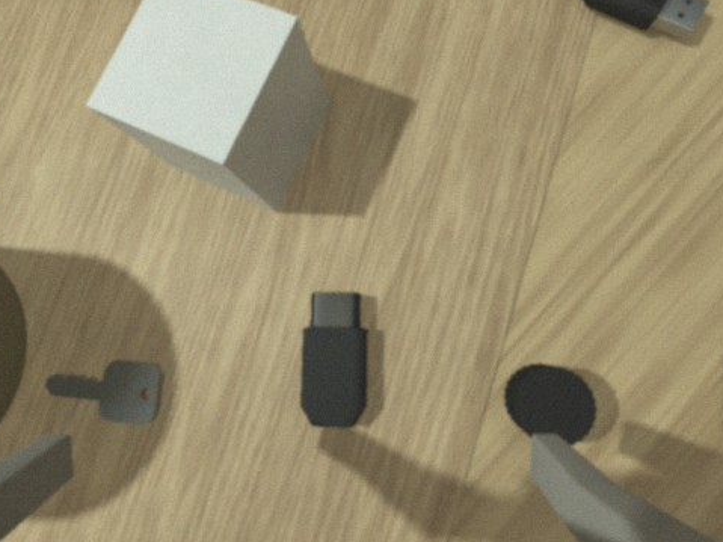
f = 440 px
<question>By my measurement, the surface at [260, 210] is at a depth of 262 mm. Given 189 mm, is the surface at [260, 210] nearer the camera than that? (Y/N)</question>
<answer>N.</answer>
